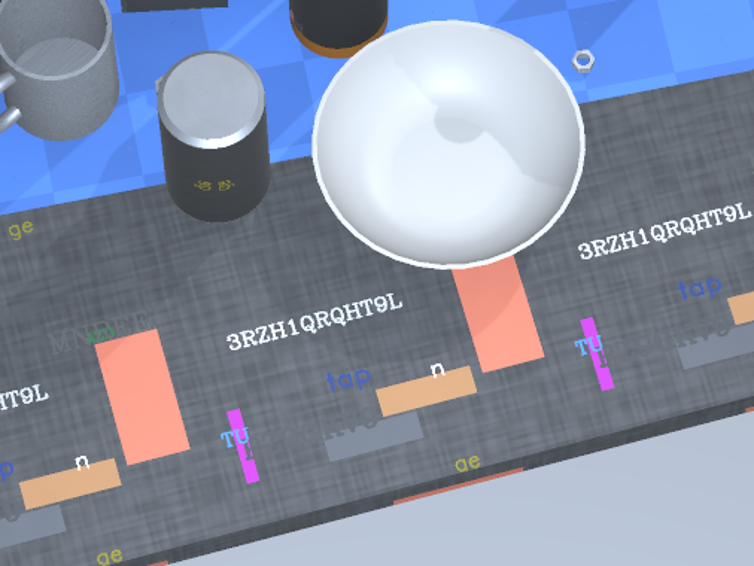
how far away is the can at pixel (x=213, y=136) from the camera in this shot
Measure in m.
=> 3.67 m
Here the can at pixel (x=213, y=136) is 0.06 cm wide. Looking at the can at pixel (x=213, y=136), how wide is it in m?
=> About 0.06 m, going by the photo. Is 0.06 cm a typo?
